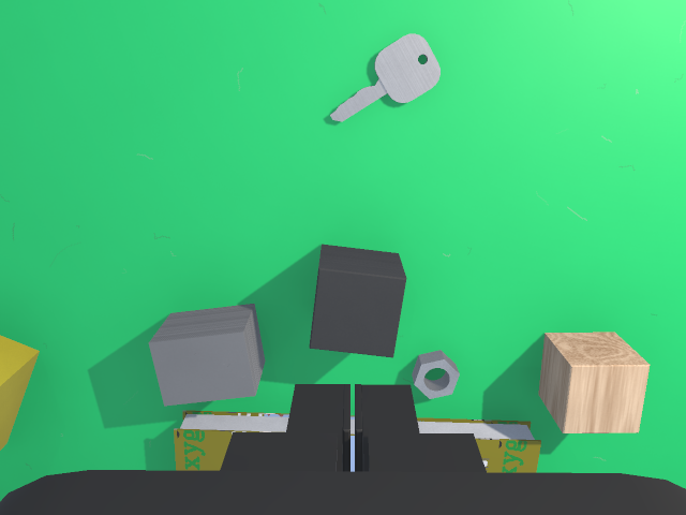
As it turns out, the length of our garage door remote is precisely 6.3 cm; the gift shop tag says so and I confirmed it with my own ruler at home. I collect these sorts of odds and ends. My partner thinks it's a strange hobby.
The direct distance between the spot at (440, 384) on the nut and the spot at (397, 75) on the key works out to 14.6 cm.
